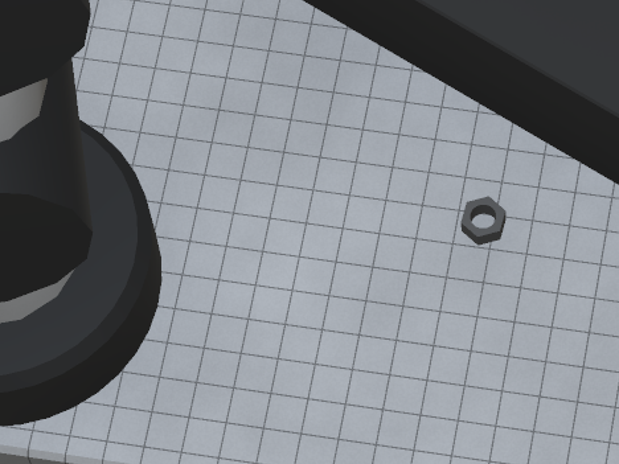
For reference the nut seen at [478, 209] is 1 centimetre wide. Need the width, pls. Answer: 1 centimetre
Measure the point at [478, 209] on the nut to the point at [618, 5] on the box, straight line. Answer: Roughly 5.8 centimetres
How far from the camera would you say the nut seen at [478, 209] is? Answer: Roughly 80.9 centimetres
